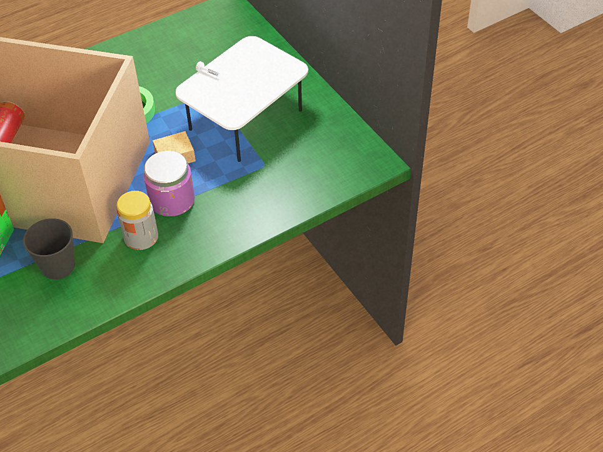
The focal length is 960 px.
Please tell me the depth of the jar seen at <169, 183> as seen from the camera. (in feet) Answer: 5.6 feet.
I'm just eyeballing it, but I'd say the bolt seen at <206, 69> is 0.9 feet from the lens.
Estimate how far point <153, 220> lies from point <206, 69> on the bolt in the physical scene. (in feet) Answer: Straight line: 1.1 feet.
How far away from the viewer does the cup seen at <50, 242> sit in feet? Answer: The cup seen at <50, 242> sits about 5.6 feet away.
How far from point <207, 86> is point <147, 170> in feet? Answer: About 0.7 feet, straight-line.
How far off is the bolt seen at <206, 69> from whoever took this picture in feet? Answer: That's 6.1 feet.
